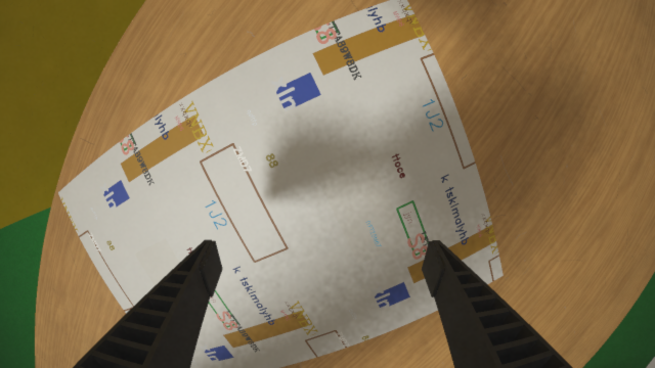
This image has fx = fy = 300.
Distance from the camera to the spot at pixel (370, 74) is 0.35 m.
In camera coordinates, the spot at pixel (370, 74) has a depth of 0.35 m.
